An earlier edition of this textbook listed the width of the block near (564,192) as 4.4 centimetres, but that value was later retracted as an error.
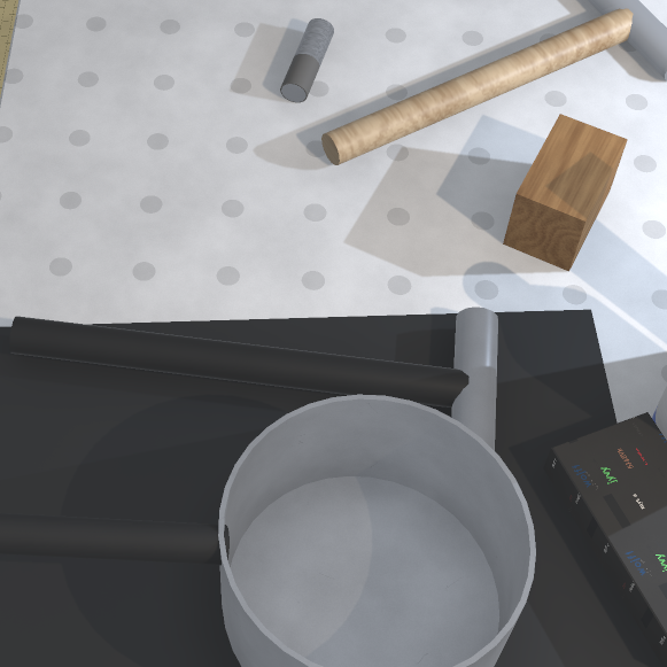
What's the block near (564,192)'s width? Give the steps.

Distance ≈ 100.6 cm
Opposite edges: (529, 173), (599, 208)
Size in the image = √((599 - 529)² + (208 - 173)²) = 78 px
Focal length ≈ 1530 px
Physical size = distance × size in the image / focal length = 100.6 × 78 / 1530 = 5.1 cm
